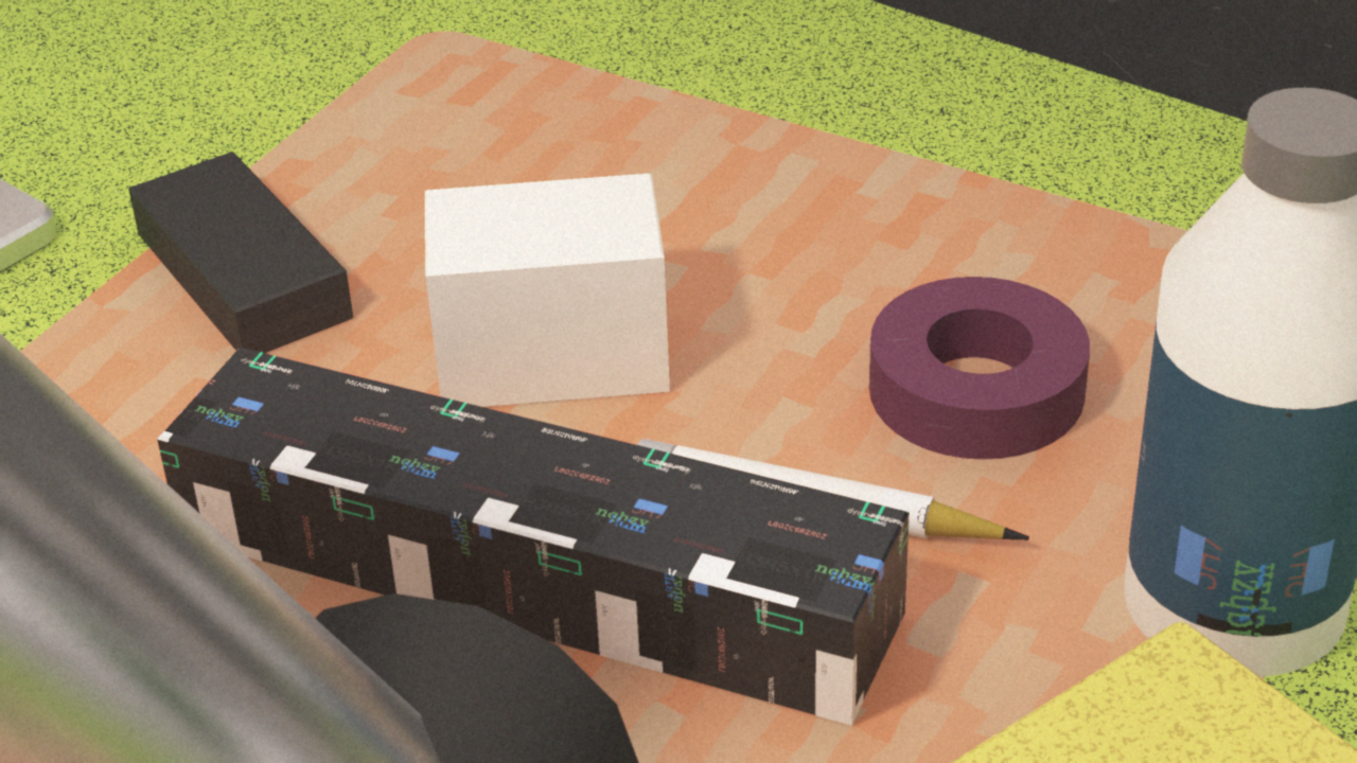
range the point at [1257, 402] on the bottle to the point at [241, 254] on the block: 33.9 centimetres
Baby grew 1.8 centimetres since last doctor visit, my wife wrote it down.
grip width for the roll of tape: 6.5 centimetres
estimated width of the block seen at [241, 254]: 4.2 centimetres
